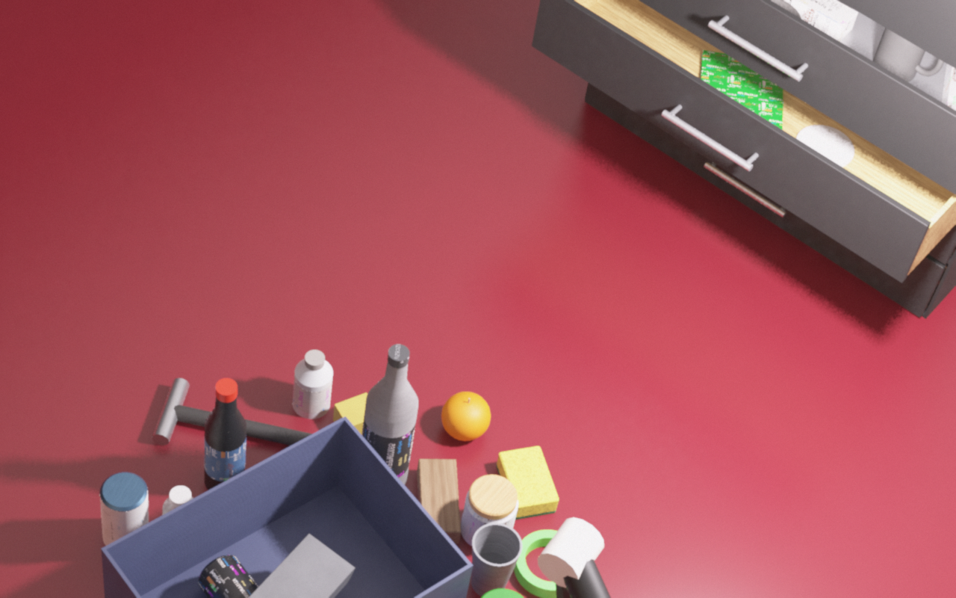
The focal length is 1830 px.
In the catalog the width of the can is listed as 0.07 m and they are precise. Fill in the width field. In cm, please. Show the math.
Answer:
True size ≈ 7.0 cm (as stated)
So the width is 7.0 cm.
